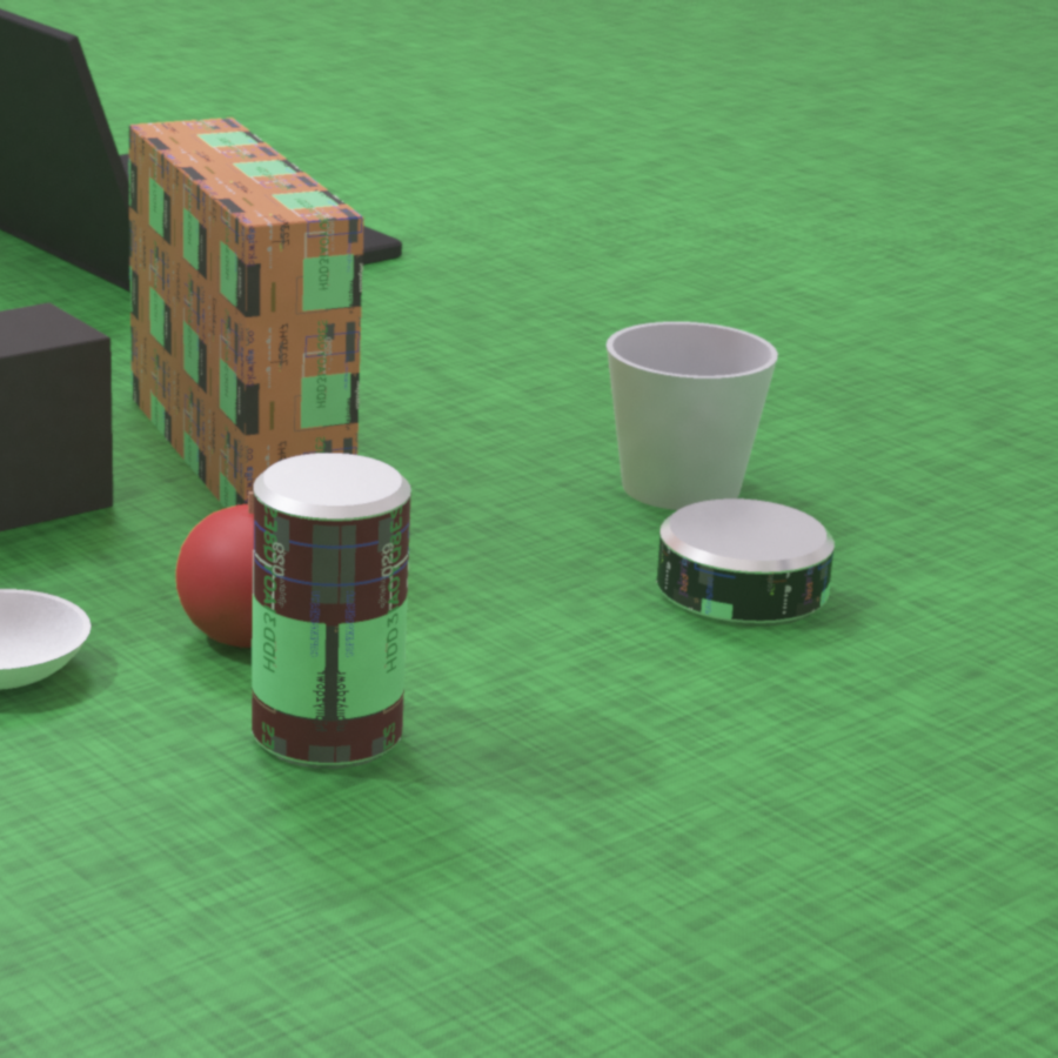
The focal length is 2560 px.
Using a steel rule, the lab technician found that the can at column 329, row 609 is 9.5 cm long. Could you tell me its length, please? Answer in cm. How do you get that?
True size ≈ 9.5 cm (given)
No estimate is needed, so the answer is 9.5 cm.
